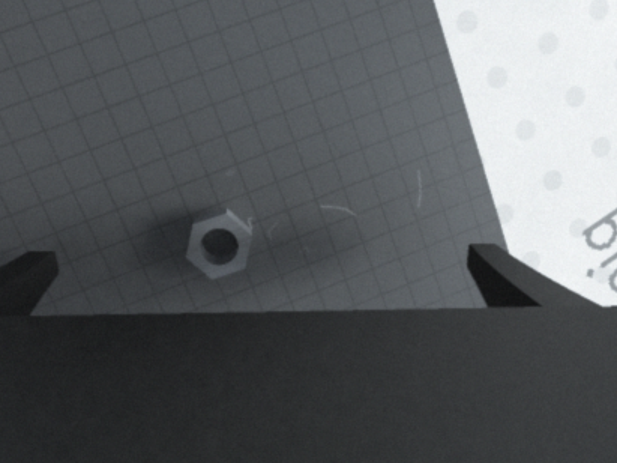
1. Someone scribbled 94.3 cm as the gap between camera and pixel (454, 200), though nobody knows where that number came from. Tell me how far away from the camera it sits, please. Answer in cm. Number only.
15.1
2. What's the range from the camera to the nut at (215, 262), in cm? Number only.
13.9
